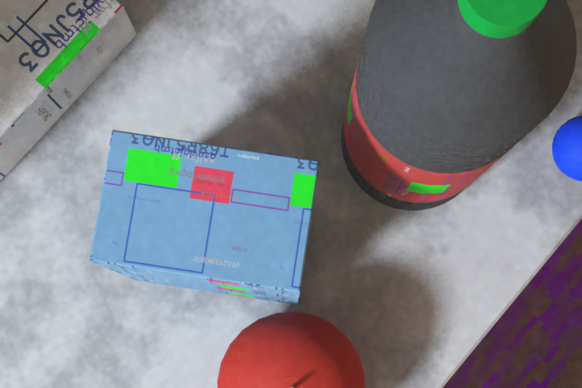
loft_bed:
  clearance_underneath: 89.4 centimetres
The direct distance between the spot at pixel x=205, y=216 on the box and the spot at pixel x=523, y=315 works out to 107.4 centimetres.
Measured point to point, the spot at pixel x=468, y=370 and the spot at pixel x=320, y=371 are 94.7 centimetres apart.
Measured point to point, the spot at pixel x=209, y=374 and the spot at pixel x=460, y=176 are 21.8 centimetres apart.
